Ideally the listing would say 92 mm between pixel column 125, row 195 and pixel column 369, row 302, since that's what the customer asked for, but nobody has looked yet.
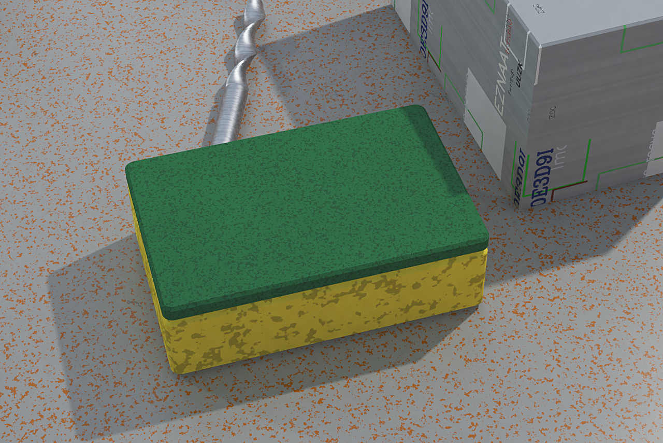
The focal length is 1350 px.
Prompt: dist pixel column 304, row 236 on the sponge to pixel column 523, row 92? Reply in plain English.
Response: Roughly 89 mm in a straight line.

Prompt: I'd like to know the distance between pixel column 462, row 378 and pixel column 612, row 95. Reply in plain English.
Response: About 109 mm.

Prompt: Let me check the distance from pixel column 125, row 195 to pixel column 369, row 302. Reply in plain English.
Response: Somewhere around 110 mm.

